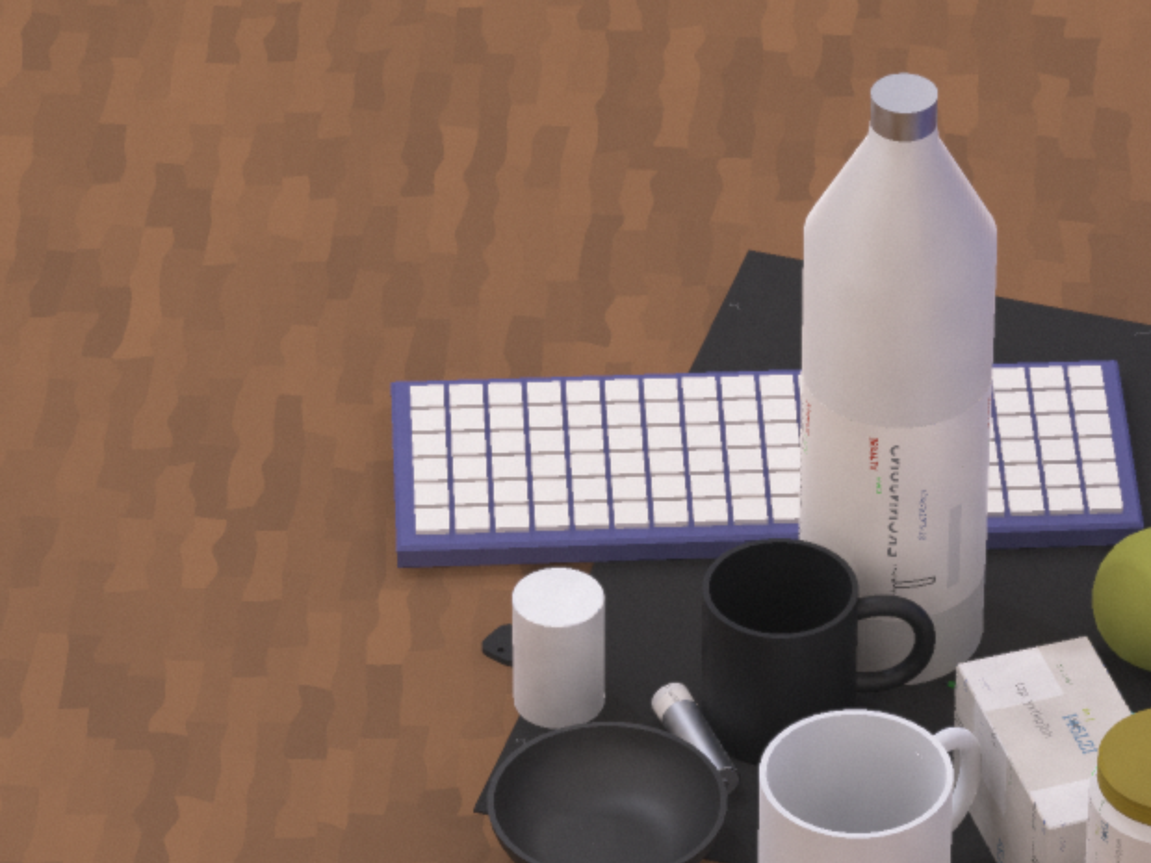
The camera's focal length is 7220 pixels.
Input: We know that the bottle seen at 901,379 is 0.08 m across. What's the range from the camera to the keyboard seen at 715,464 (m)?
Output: 3.25 m.
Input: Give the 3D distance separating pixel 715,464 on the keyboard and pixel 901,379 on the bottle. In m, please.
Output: 0.22 m.
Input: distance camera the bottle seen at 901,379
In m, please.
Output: 3.05 m.
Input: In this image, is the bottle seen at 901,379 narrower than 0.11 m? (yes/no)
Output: Yes.
